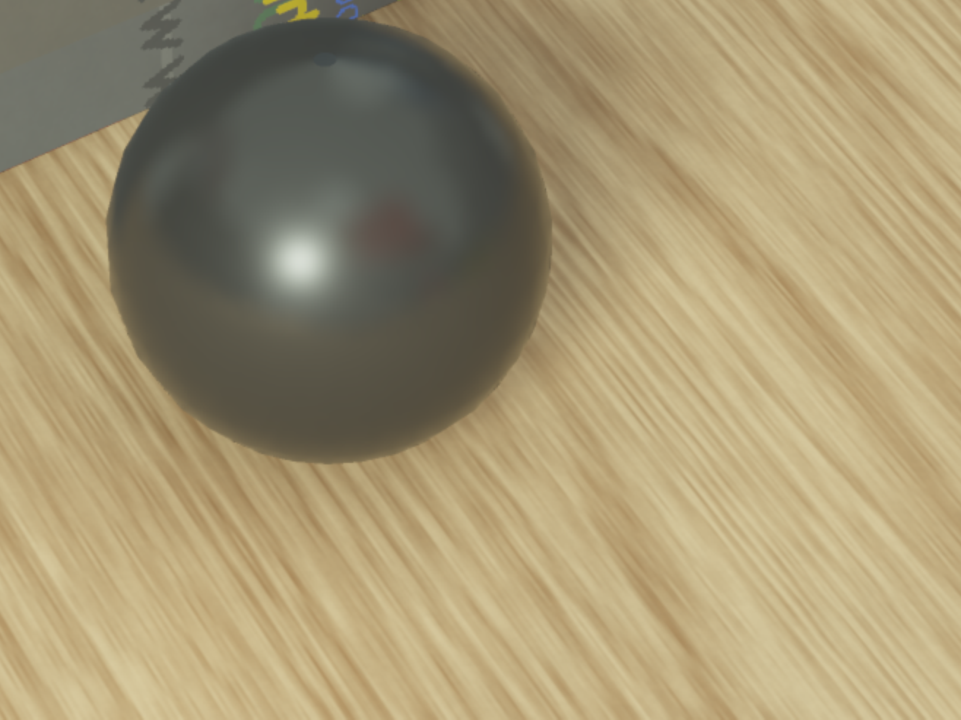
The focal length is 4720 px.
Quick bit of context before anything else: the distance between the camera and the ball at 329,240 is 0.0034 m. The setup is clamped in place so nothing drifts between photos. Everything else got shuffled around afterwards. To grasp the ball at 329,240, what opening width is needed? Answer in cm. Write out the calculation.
0.0034 m can't be right, so I'll go by the picture.
Distance from the camera ≈ 41.4 cm
Endpoints: (108, 255), (551, 225)
Apparent span = √((551 − 108)² + (255 − 225)²) = 444 px
Real span = distance from the camera × apparent span ÷ focal length = 41.4 × 444 ÷ 4720 = 3.9 cm
